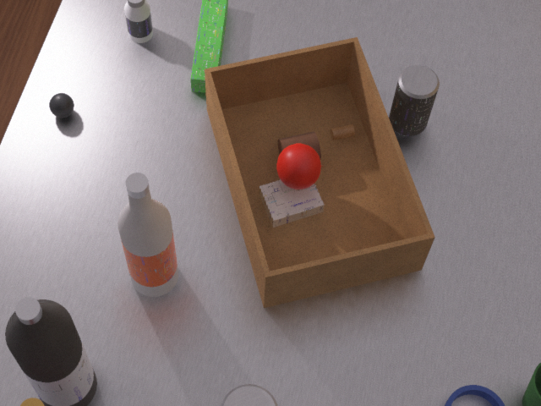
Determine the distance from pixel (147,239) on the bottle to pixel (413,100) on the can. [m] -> roughly 0.51 m
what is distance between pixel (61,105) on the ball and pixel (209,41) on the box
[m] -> roughly 0.28 m
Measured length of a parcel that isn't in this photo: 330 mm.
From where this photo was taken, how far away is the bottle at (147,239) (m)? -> roughly 1.35 m
